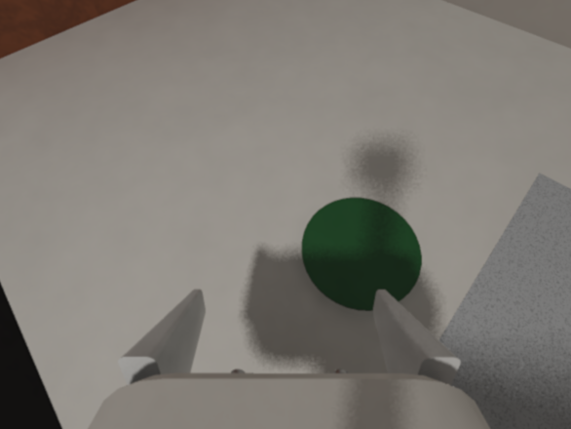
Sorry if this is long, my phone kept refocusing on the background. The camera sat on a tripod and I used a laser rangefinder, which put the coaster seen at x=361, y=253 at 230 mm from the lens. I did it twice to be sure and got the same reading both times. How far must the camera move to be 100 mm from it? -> 130 mm
